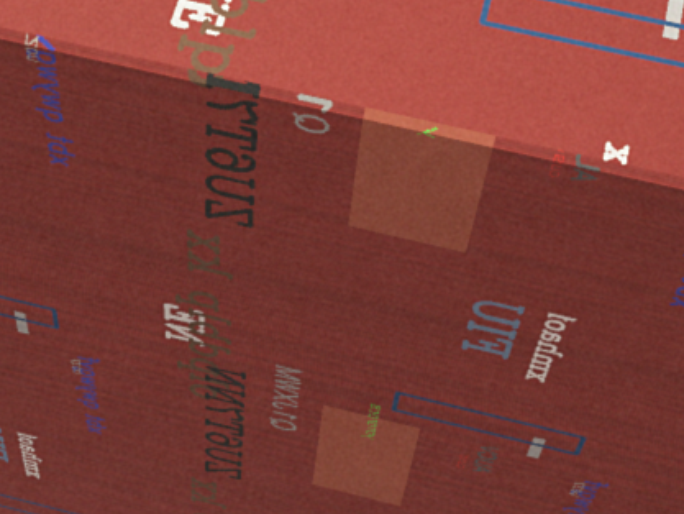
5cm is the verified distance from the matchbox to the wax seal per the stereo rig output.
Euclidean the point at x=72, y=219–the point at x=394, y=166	4.3cm
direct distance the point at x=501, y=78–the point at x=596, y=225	1.8cm
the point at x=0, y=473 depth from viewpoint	26cm
